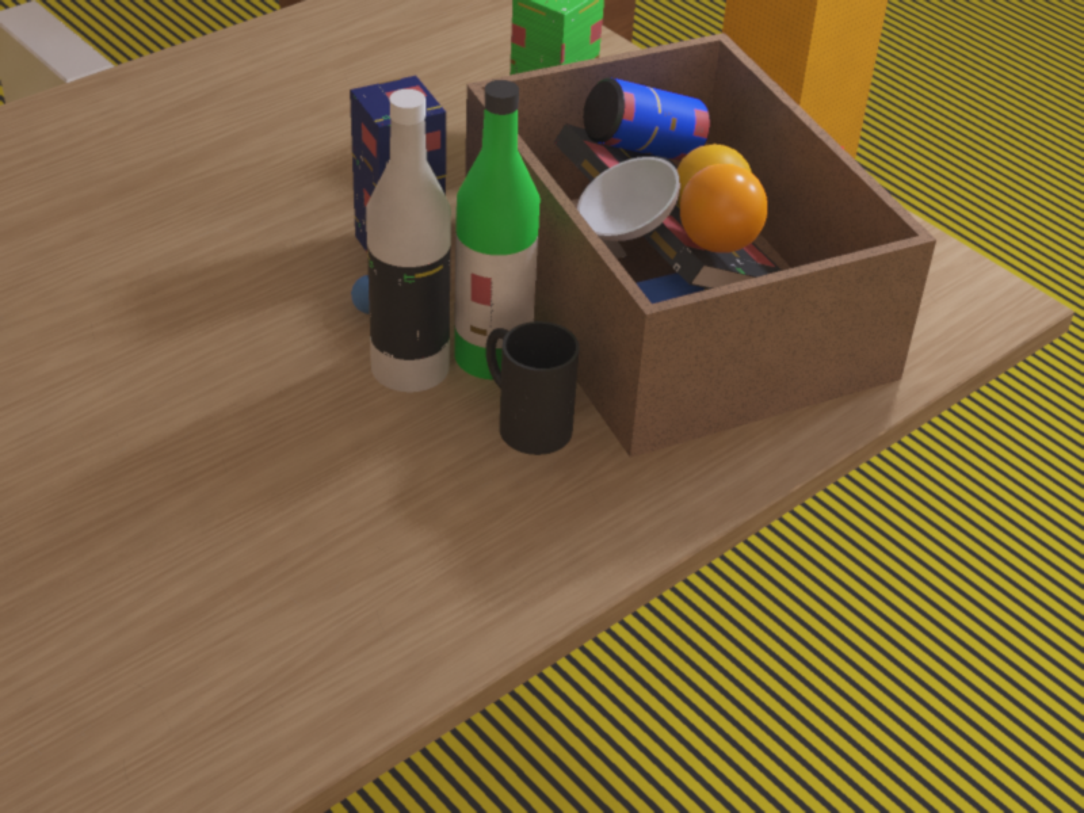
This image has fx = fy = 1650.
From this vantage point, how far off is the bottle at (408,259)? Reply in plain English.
I'd estimate 1.48 metres.
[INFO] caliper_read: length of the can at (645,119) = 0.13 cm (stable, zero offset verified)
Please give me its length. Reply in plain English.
0.13 cm can't be right. It looks like about 0.13 metres.
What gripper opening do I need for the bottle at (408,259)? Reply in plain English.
Probably around 0.07 metres.
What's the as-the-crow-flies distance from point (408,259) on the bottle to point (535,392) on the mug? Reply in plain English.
Somewhere around 0.16 metres.
